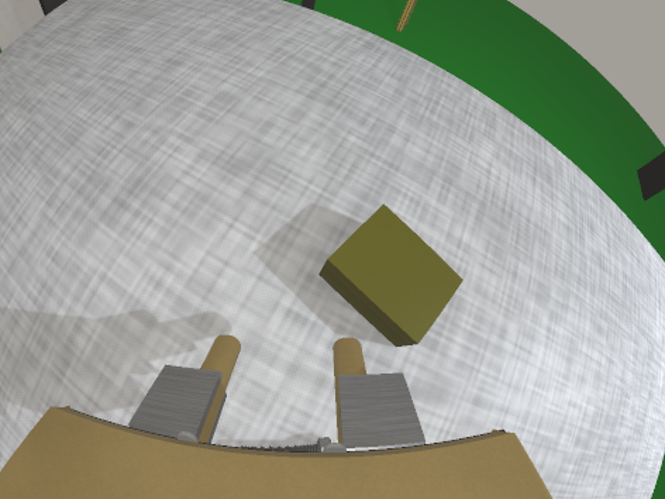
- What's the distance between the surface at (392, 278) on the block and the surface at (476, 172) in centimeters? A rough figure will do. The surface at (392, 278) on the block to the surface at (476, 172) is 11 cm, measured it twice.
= 11
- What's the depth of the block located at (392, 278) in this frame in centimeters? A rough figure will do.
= 12
